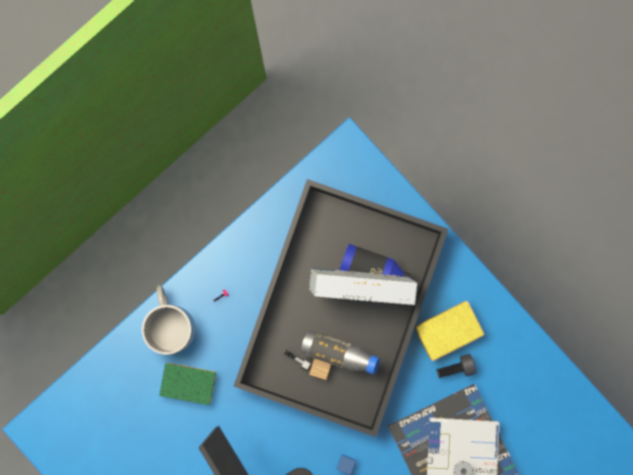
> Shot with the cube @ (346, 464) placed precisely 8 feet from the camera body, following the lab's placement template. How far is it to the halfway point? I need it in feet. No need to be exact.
4 feet.
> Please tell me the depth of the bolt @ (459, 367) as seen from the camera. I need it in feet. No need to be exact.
About 8 feet.
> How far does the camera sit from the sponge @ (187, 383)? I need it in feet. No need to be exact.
About 8 feet.
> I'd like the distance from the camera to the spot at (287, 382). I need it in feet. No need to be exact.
About 8 feet.
